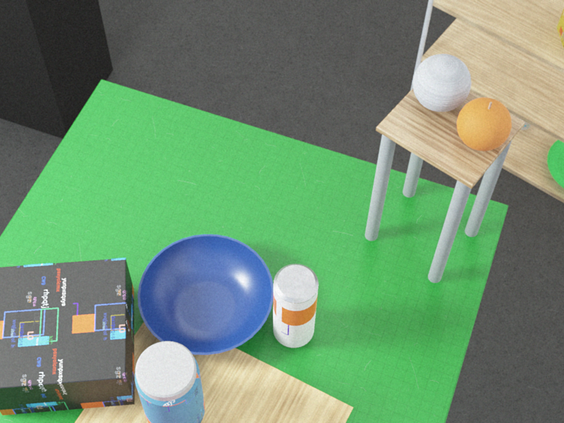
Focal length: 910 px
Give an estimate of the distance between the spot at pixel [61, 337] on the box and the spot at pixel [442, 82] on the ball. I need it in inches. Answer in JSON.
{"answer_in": 21.1}

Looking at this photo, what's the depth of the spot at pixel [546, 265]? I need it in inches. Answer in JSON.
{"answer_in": 89.9}

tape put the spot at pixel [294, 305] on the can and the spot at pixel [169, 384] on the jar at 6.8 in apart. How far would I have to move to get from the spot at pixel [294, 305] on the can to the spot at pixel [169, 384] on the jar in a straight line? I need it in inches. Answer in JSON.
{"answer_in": 6.8}

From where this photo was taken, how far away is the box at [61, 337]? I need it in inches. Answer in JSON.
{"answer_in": 42.5}

